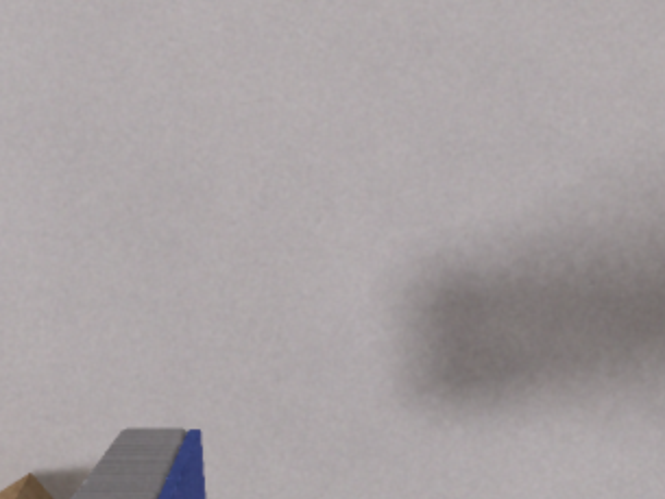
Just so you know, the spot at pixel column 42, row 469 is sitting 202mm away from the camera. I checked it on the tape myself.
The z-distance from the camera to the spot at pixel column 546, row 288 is 187mm.
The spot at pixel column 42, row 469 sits 202mm from the camera.
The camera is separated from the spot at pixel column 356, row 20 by 175mm.
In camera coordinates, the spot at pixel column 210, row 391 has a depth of 196mm.
